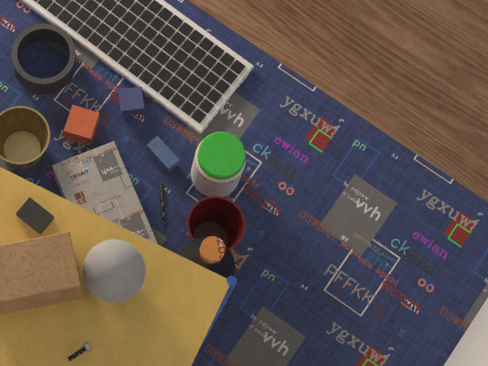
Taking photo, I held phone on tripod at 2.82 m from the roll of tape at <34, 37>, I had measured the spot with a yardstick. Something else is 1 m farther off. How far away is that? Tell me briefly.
It works out to 3.82 m.
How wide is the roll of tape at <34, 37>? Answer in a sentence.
The width of the roll of tape at <34, 37> is 0.13 m.
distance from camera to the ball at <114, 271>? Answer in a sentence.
Along the camera's viewing axis, the ball at <114, 271> is 1.97 m out.
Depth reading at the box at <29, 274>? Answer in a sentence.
Along the camera's viewing axis, the box at <29, 274> is 1.95 m out.
